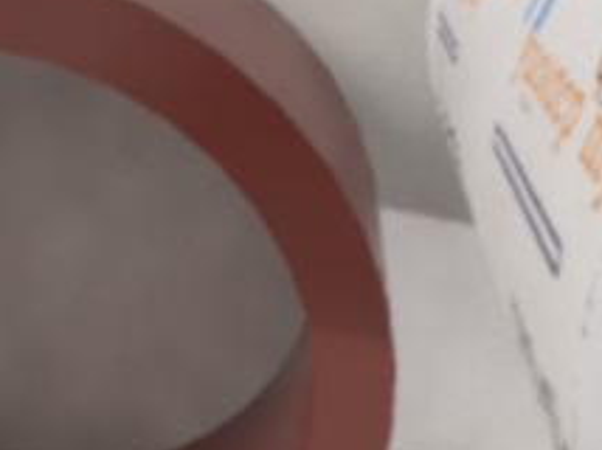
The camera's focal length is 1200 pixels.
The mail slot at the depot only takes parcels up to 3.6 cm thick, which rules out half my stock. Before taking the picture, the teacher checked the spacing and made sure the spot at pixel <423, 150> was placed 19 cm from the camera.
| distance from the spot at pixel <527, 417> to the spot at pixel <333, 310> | 7.5 cm. |
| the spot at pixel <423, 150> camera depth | 19 cm. |
